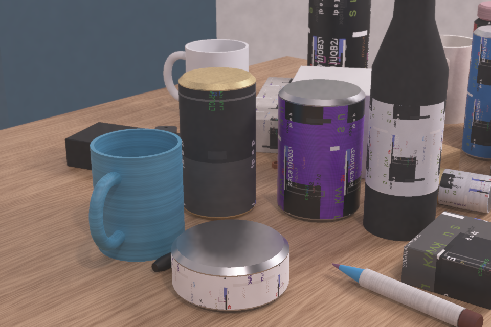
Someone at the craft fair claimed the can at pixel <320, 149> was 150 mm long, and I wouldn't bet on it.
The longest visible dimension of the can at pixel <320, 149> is 126 mm.
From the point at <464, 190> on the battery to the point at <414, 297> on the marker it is 178 mm.
